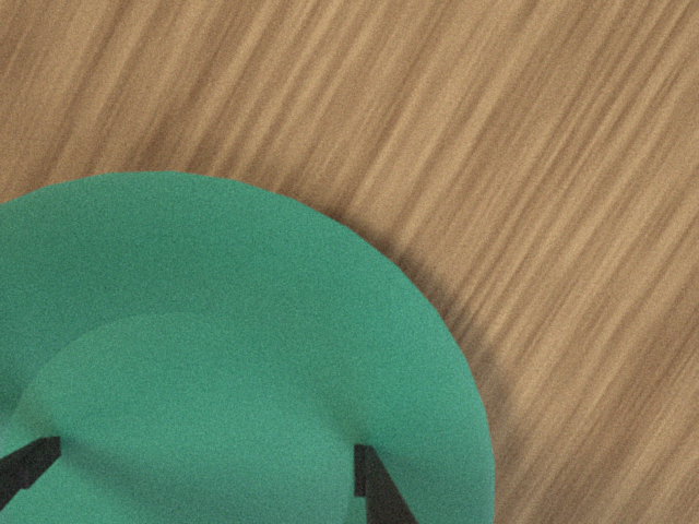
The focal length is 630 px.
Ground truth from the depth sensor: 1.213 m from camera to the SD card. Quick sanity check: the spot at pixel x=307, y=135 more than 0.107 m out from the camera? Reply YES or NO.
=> YES
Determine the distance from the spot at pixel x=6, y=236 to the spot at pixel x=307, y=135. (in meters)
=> 0.072 m
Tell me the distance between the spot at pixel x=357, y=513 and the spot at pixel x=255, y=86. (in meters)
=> 0.111 m
